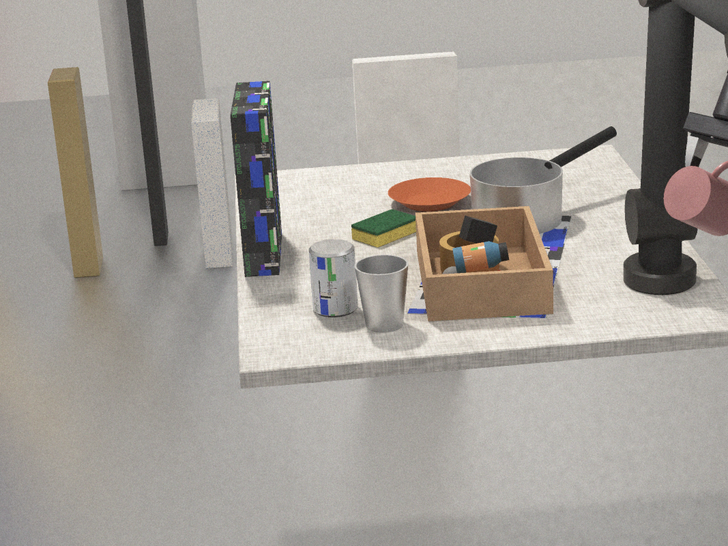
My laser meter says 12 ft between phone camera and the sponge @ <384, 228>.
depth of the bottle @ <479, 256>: 10.8 ft.
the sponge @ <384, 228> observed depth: 12 ft.
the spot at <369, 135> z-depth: 17.2 ft.
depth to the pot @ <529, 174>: 12.5 ft.
